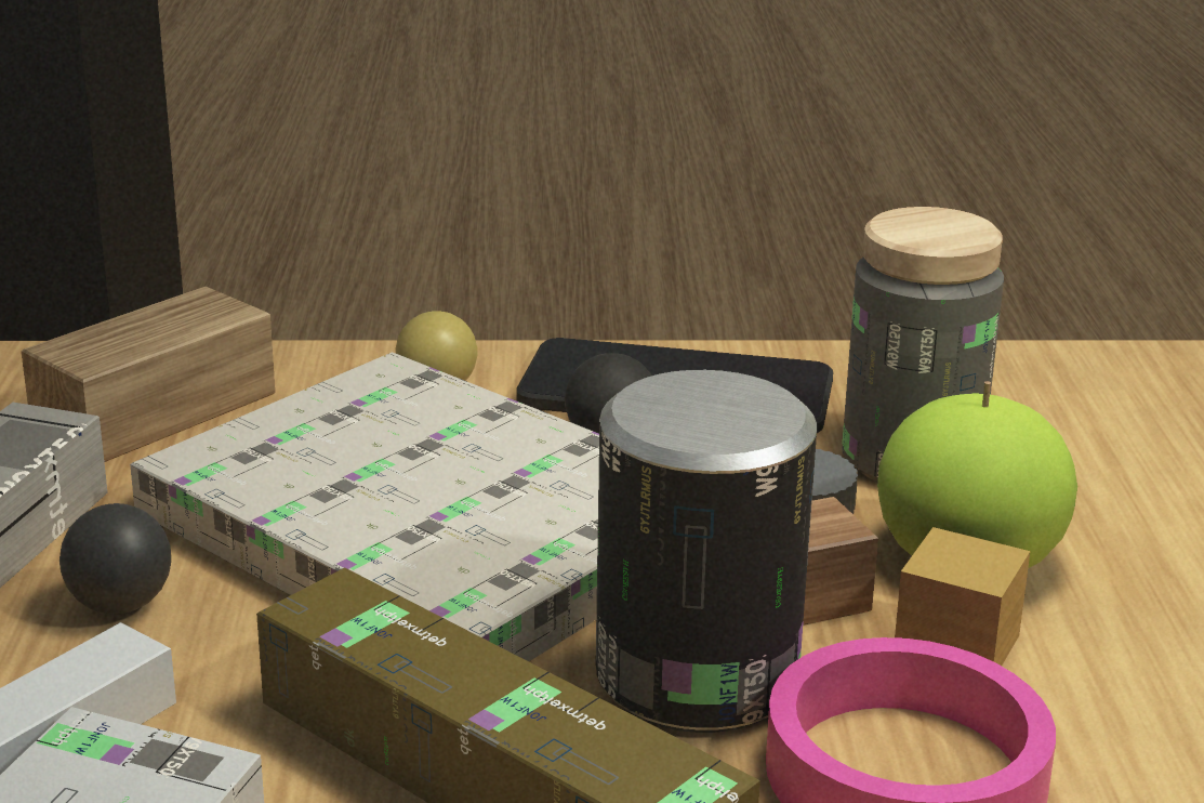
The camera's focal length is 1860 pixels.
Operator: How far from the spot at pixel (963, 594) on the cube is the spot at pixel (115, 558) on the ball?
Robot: approximately 314 mm
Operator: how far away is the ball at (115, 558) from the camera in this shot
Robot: approximately 705 mm
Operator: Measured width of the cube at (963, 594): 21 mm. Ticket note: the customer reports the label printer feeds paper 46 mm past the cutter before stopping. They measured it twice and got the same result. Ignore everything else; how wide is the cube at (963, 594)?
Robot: 21 mm
